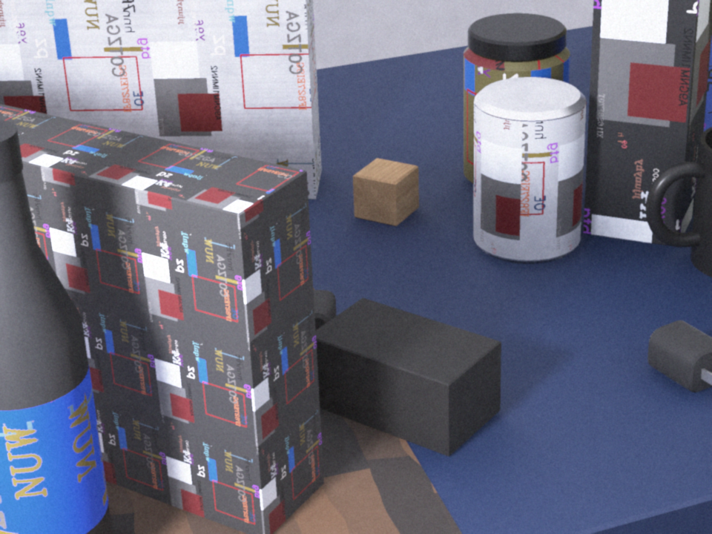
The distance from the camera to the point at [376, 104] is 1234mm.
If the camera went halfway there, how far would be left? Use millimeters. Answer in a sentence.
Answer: Going by the figure you gave, it's 617 millimetres.
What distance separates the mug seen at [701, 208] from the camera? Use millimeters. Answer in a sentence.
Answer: The depth is 921 millimetres.
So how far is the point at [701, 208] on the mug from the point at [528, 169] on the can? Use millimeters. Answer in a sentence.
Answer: It comes to 117 millimetres.
